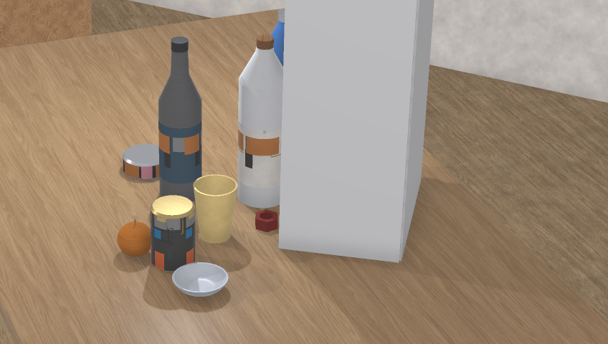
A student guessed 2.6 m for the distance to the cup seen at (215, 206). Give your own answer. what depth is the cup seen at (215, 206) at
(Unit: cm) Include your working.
Actual span ≈ 11.7 cm
Endpoints: (213, 174), (222, 241)
Apparent span = √((222 - 213)² + (241 - 174)²) = 68 px
Focal length ≈ 1620 px
Distance from the camera = focal length × actual span / apparent span = 1620 × 11.7 / 68 = 278.7 cm
